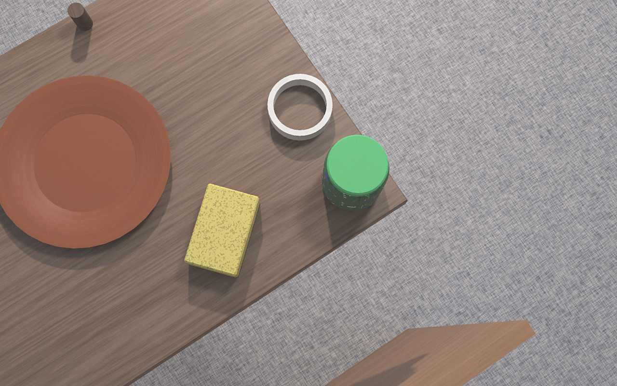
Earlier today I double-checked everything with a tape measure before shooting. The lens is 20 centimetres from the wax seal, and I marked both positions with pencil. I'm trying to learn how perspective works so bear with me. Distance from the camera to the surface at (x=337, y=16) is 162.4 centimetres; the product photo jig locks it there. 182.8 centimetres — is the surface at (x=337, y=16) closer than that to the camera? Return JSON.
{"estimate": true}
